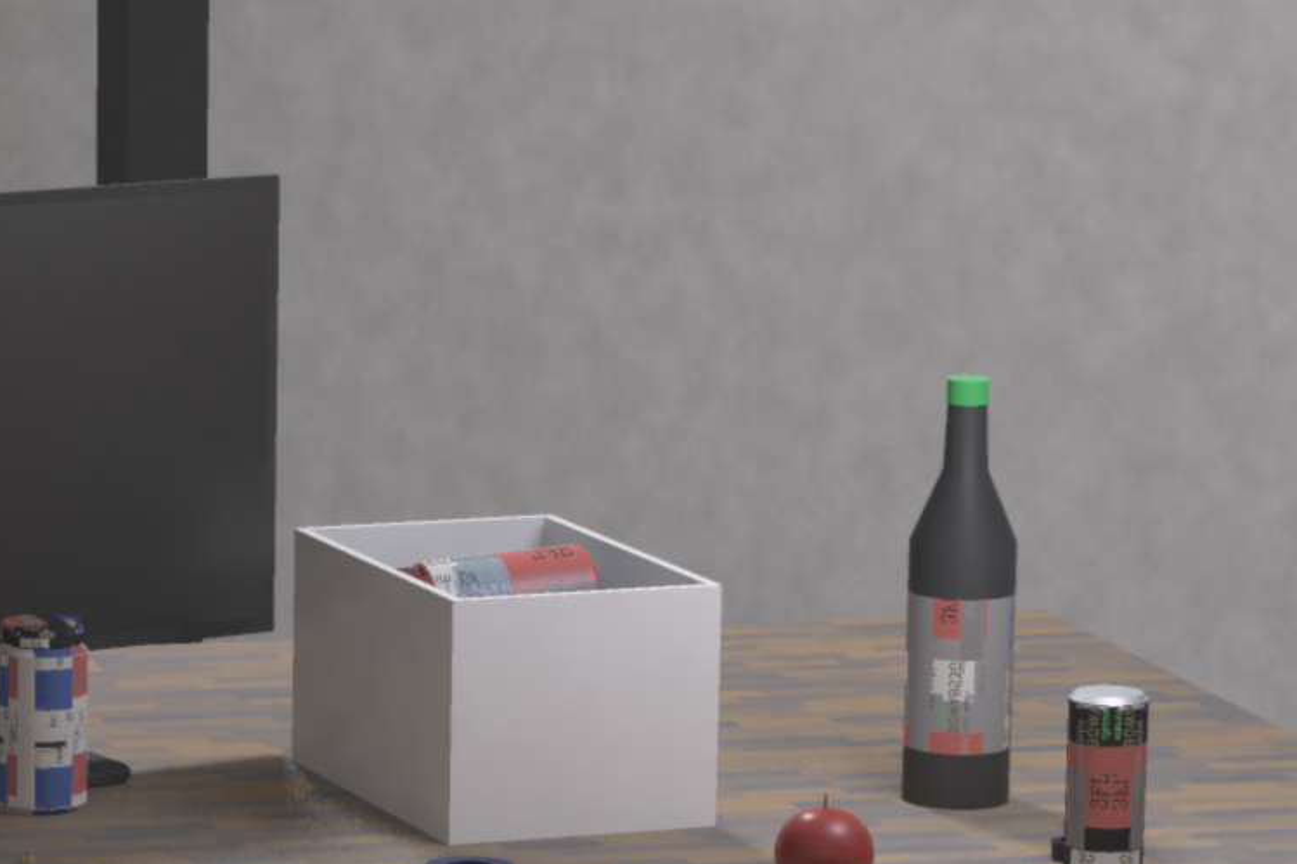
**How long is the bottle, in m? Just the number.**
0.3

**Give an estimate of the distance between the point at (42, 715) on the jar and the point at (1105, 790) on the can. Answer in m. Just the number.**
0.74

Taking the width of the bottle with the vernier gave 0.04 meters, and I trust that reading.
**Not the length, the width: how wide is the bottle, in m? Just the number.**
0.04

